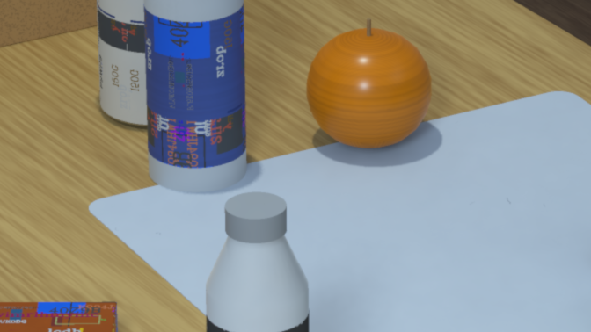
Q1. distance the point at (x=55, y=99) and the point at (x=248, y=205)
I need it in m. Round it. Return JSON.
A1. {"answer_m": 0.5}

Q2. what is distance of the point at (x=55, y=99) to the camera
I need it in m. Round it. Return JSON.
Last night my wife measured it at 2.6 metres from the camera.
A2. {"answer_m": 2.6}

